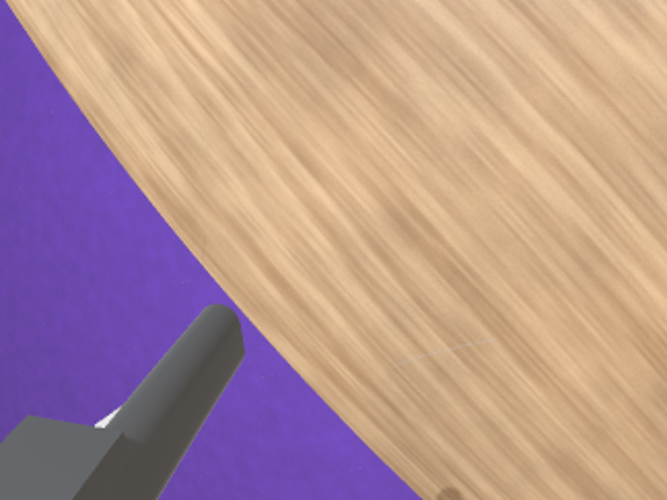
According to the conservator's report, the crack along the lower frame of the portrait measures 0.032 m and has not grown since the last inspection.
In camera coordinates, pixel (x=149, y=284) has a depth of 1.626 m.
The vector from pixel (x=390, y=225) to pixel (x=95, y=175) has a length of 1.559 m.
